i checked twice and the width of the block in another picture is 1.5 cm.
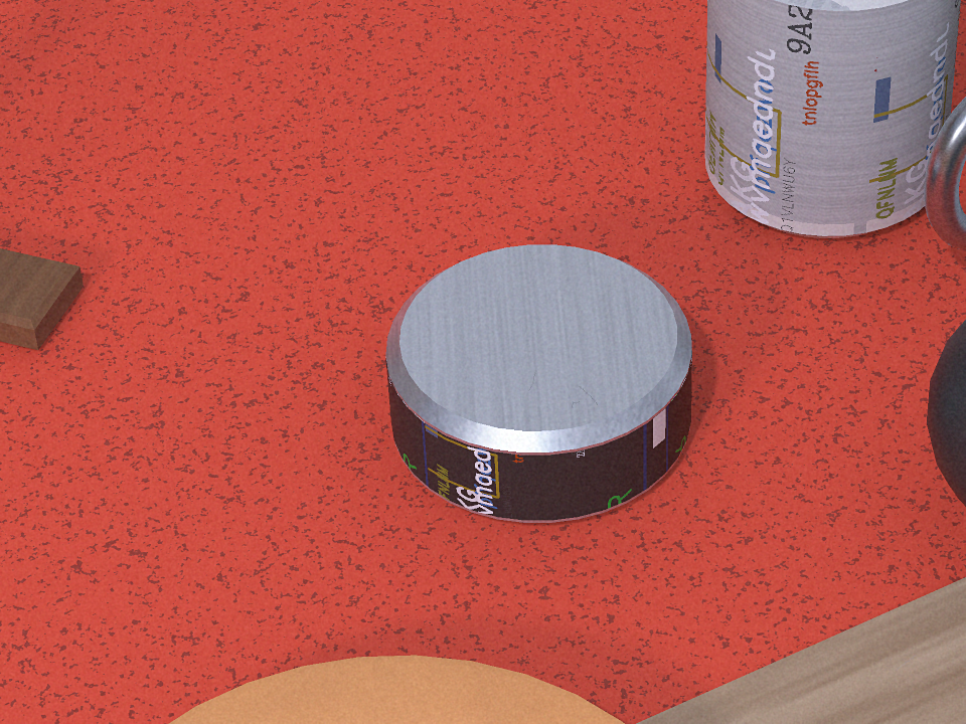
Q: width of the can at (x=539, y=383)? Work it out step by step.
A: Distance ≈ 79.6 cm
Endpoints: (388, 383), (691, 383)
Span in the image = 691 − 388 = 303 px
Focal length ≈ 2900 px
Real span = distance × span in the image / focal length = 79.6 × 303 / 2900 = 8.3 cm
